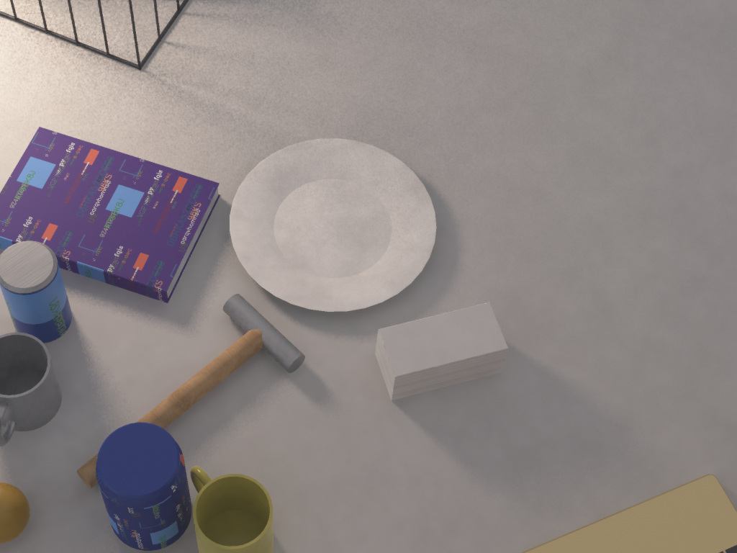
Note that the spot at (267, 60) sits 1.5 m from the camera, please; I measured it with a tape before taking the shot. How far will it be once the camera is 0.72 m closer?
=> 0.78 m.
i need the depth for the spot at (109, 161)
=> 1.39 m.
